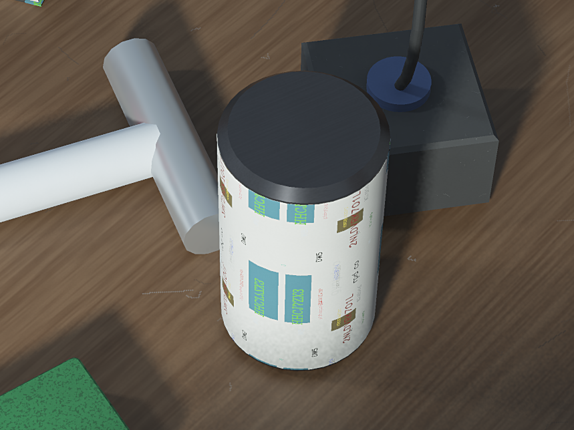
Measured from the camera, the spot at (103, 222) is 0.833 metres away.
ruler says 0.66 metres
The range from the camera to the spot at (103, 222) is 0.66 metres.
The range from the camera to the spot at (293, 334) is 0.603 metres.
